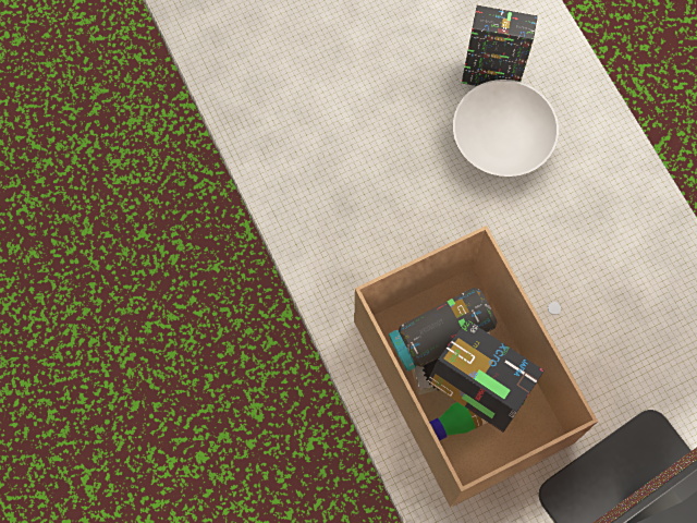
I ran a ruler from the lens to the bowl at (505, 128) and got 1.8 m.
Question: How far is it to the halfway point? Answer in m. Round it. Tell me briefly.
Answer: That comes to 0.9 m.

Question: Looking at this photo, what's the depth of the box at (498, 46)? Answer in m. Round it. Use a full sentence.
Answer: The distance from the camera to the box at (498, 46) is 1.7 m.

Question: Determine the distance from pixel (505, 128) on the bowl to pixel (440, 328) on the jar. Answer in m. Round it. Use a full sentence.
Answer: The direct distance between pixel (505, 128) on the bowl and pixel (440, 328) on the jar works out to 0.4 m.

